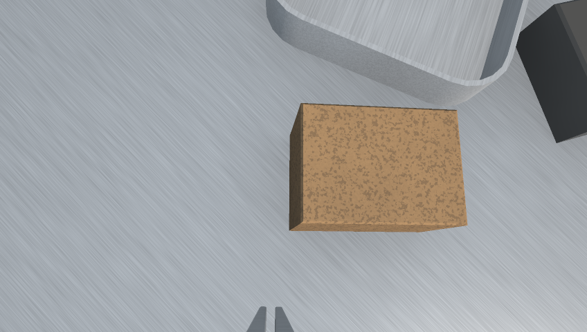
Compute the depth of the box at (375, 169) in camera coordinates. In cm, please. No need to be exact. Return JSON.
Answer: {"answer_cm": 15}
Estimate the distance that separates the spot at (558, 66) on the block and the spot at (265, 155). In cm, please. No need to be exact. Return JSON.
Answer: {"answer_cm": 15}
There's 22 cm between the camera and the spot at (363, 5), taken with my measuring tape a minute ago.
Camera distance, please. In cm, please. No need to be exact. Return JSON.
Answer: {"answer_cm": 22}
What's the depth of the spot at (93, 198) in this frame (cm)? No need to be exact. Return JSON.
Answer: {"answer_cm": 19}
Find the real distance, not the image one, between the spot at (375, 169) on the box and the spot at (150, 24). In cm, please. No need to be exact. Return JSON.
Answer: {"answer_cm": 14}
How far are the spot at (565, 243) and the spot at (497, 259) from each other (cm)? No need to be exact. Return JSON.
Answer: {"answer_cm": 4}
